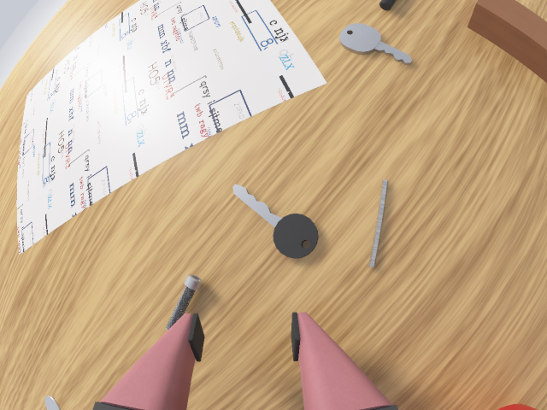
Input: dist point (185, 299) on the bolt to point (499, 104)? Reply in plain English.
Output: About 210 mm.
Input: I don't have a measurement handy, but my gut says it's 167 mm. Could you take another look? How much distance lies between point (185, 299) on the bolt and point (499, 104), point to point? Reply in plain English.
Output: Roughly 210 mm in a straight line.
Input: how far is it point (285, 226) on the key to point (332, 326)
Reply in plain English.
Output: Looks like 54 mm.
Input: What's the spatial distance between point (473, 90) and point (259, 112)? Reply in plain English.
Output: 130 mm or so.
